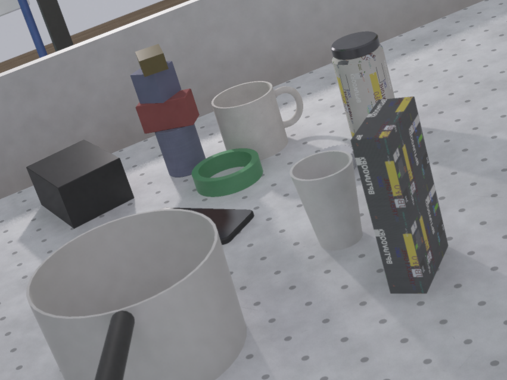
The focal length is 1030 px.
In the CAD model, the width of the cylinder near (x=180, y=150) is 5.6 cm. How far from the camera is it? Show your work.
Physical span ≈ 5.6 cm, as given
Endpoints: (163, 156), (200, 144)
Span in the image = √((200 - 163)² + (156 - 144)²) = 39 px
Distance = focal length × physical span / span in the image = 1030 × 5.6 / 39 = 147.9 cm
